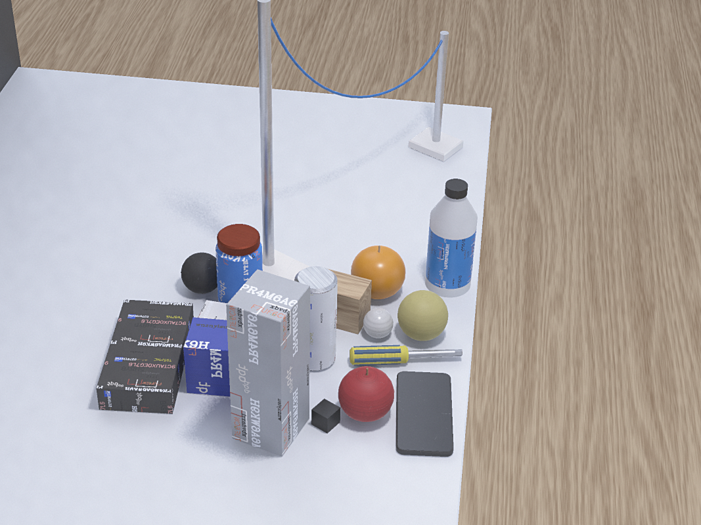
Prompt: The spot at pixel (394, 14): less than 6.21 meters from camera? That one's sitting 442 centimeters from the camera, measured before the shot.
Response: yes

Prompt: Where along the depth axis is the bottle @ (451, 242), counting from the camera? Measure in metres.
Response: 1.7

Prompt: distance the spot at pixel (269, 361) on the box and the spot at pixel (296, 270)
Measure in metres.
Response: 0.37

